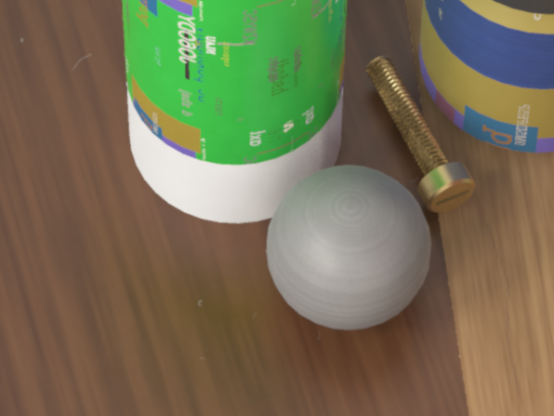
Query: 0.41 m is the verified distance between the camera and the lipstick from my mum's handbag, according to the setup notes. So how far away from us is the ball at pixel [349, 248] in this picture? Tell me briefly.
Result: 1.33 m or so.
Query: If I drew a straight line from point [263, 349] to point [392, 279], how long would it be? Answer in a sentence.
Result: My estimate is 0.06 m.
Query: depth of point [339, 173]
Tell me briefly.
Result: Roughly 1.35 m from the viewpoint.
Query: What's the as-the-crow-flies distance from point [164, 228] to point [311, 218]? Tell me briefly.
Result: Straight line: 0.08 m.
